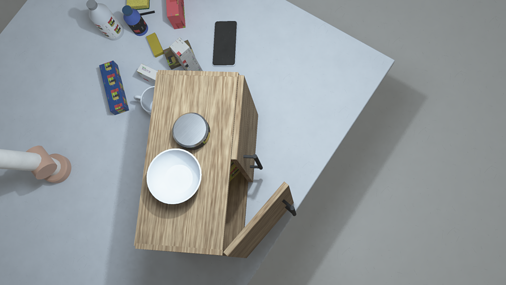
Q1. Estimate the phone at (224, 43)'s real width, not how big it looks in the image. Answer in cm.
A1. 8 cm

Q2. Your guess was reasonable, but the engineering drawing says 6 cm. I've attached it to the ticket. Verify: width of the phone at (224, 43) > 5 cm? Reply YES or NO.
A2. YES

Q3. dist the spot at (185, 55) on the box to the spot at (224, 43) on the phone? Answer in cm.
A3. 17 cm

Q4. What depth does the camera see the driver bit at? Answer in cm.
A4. 129 cm

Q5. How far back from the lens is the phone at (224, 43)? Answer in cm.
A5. 124 cm

